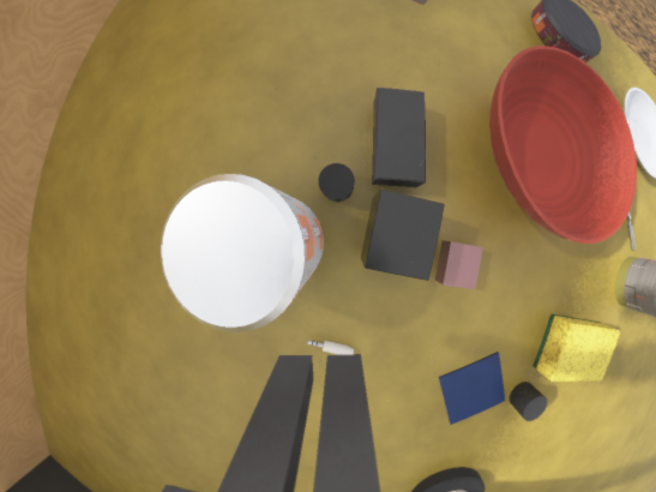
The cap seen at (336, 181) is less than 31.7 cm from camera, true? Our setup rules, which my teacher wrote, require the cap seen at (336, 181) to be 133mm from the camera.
Yes

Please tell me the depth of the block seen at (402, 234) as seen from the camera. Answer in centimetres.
17

